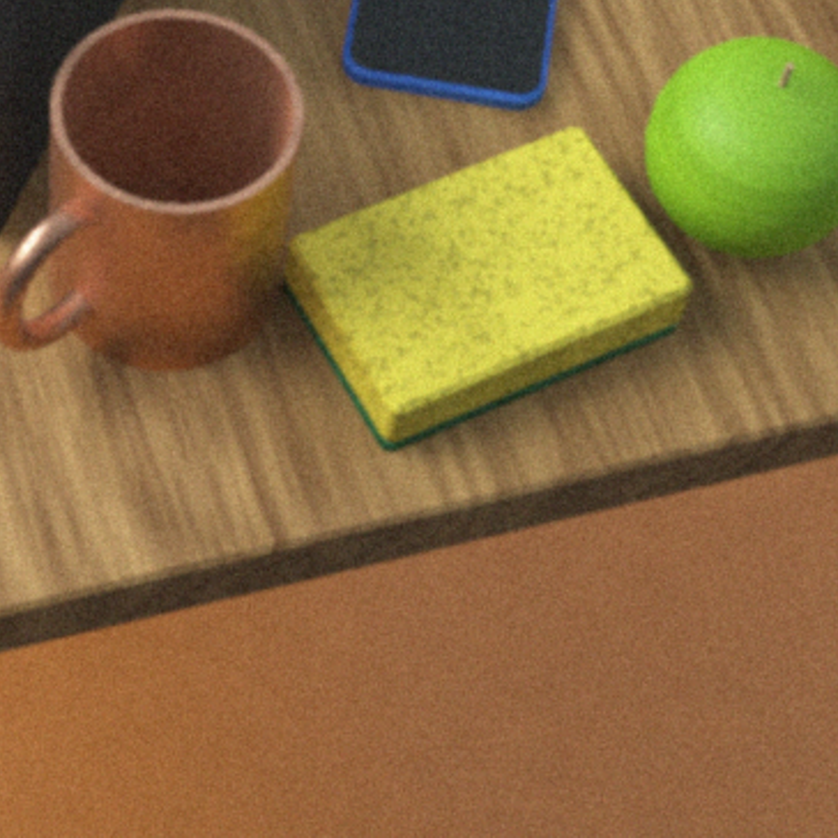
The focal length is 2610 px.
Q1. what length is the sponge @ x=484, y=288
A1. Around 0.113 m

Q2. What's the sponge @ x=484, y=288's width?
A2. Around 0.074 m

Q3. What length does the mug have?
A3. Around 0.114 m

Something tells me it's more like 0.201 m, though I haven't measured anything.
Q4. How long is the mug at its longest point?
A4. Around 0.114 m

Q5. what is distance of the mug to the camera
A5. Around 0.854 m

